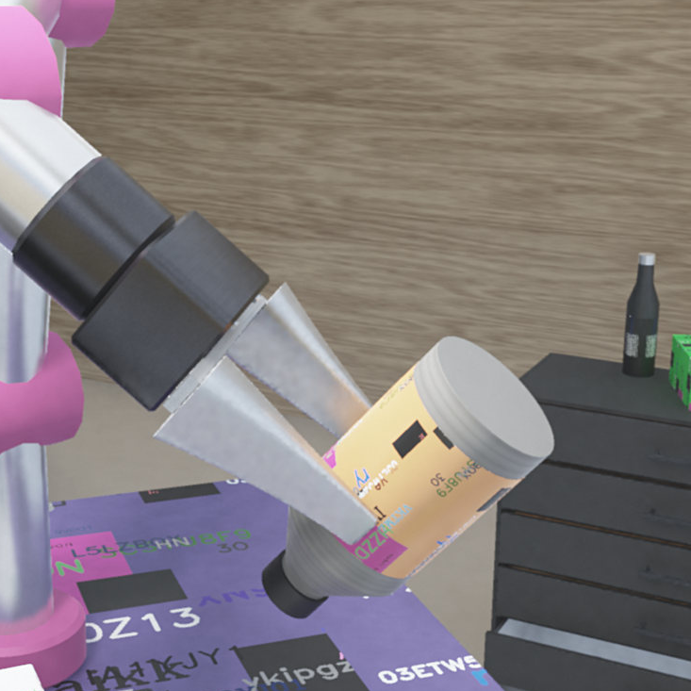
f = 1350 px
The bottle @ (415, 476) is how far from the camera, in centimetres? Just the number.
55

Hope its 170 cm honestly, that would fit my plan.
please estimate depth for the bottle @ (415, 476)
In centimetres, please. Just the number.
55

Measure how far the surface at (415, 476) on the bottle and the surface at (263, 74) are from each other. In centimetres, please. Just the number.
332

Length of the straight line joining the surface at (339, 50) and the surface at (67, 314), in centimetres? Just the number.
129

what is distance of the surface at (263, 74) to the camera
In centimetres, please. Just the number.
376

